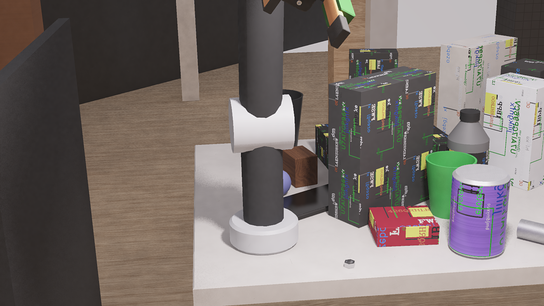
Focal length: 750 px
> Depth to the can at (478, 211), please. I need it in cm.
97
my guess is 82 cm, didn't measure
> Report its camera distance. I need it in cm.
97
